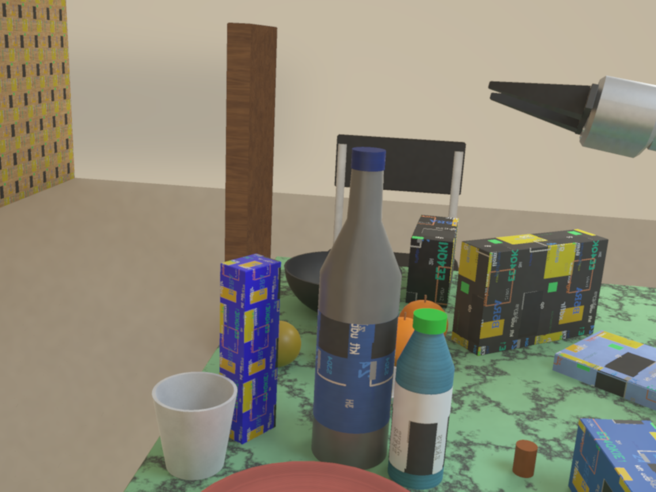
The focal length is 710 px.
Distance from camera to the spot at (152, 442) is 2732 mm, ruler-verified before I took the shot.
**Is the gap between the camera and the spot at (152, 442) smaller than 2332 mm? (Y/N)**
N

